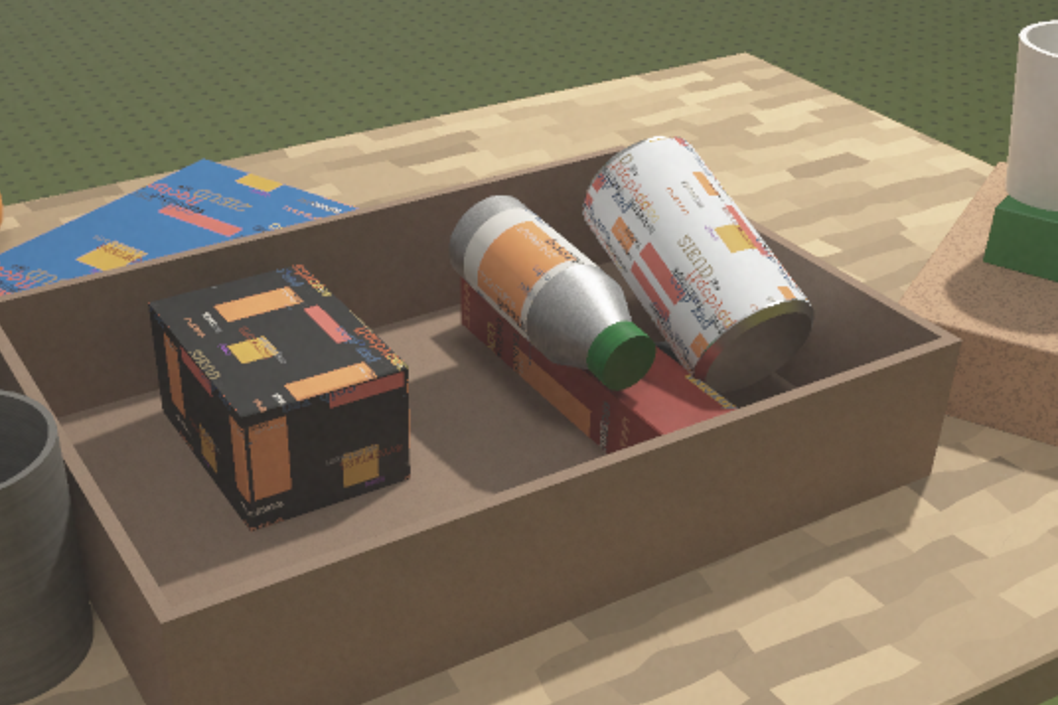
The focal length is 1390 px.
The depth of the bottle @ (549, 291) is 65cm.
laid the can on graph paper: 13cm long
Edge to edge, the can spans 6cm.
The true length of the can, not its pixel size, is 13cm.
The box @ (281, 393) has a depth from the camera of 60cm.
